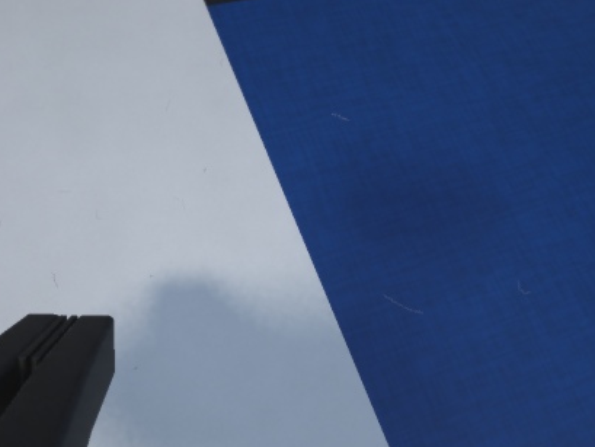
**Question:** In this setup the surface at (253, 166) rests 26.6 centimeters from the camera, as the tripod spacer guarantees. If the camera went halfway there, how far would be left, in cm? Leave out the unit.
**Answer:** 13.3

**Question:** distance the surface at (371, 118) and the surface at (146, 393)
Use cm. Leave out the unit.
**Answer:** 17.6

